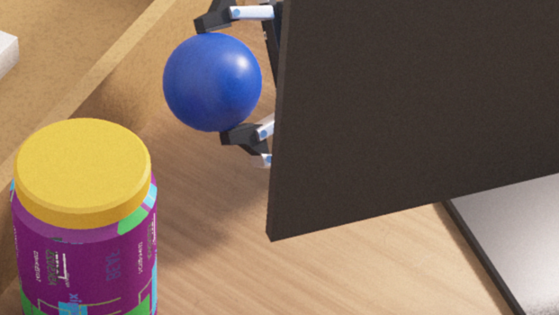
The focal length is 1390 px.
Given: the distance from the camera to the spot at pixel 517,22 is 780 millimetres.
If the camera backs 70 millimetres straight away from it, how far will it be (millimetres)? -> 850 millimetres.
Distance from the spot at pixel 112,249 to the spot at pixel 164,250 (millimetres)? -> Roughly 152 millimetres.
